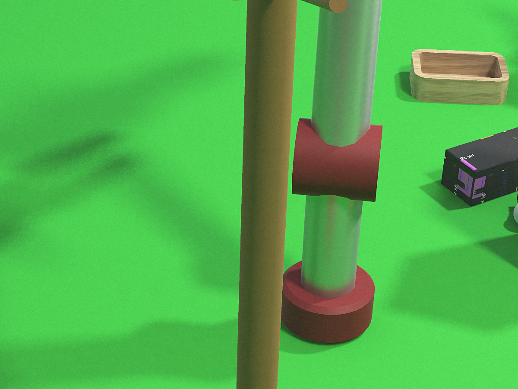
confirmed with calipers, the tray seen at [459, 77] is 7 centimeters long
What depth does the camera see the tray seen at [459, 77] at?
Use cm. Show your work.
Real size ≈ 7.0 cm (from the question)
Edges: (409, 74), (508, 79)
Size in pixels = √((508 − 409)² + (79 − 74)²) = 99 px
Focal length ≈ 1230 px
Distance = focal length × real size / size in pixels = 1230 × 7.0 / 99 = 87.0 cm
